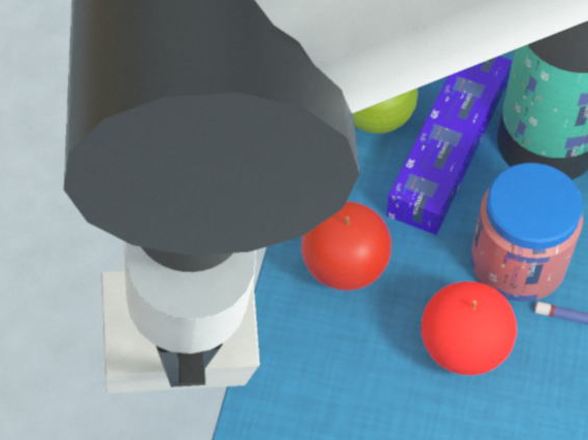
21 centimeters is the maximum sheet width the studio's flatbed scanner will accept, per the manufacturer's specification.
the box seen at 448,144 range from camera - 107 centimeters
